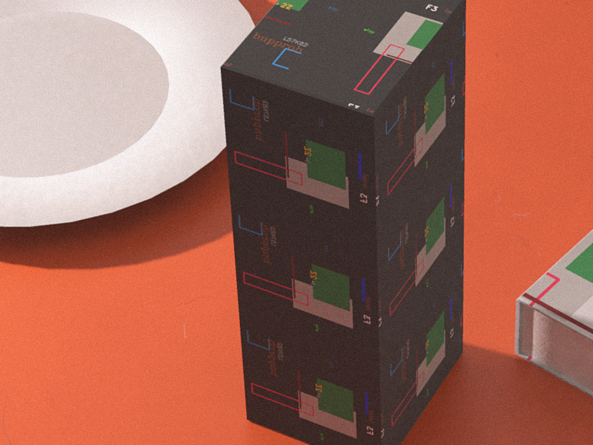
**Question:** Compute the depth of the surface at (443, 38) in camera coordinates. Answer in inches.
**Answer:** Roughly 39.3 inches

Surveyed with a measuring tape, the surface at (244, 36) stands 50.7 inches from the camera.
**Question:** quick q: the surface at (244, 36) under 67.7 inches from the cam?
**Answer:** Yes

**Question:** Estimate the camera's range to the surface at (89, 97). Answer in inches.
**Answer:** Roughly 50.2 inches

